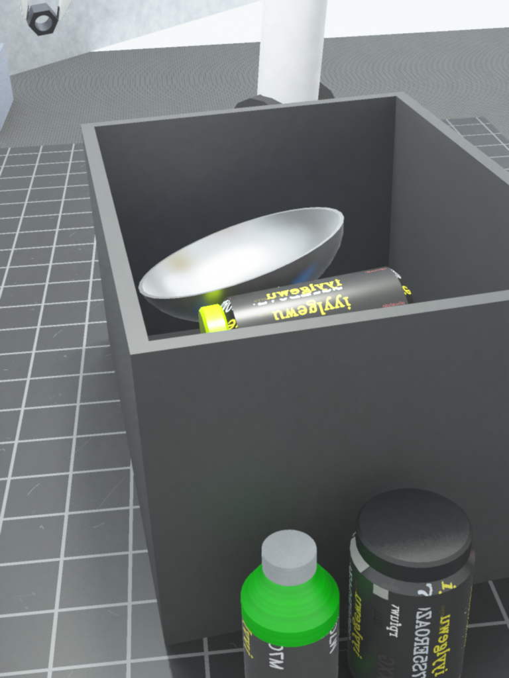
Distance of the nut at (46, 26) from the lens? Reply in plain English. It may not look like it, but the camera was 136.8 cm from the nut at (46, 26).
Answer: Based on your figure, 136.8 cm.
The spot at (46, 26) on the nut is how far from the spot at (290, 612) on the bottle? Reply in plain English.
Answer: I get 110.4 cm.
